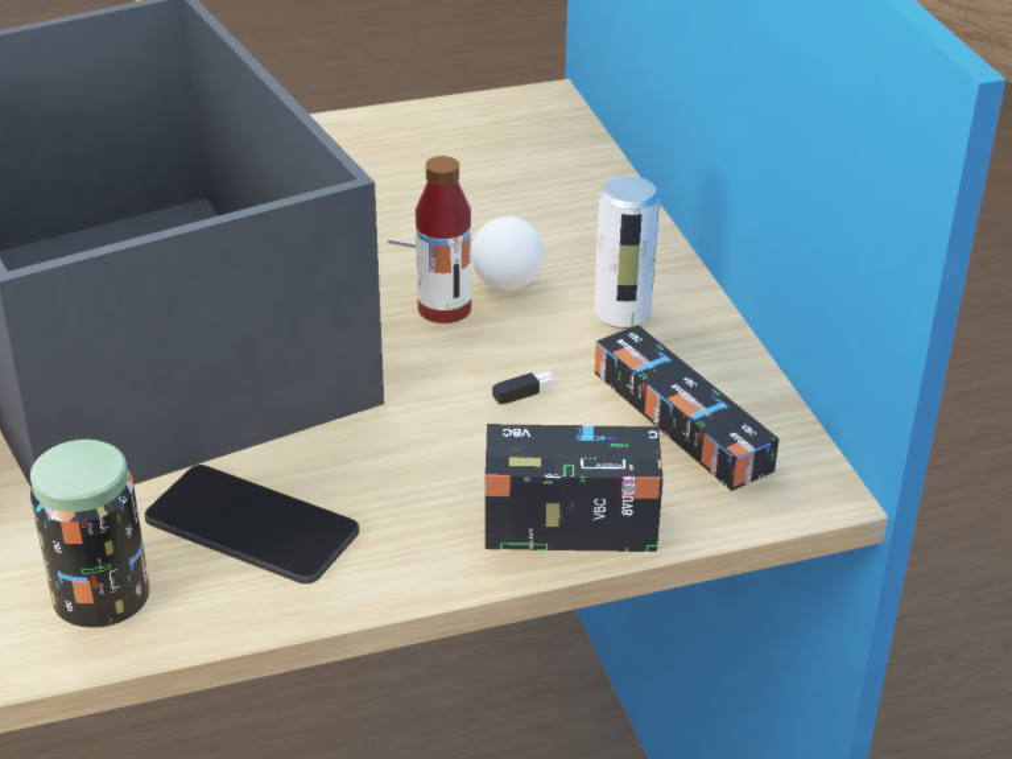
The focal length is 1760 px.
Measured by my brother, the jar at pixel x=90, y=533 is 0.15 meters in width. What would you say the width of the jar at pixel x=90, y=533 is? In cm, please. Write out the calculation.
Actual size = 15.0 cm (as stated)
No estimate is needed, so the answer is 15.0 cm.
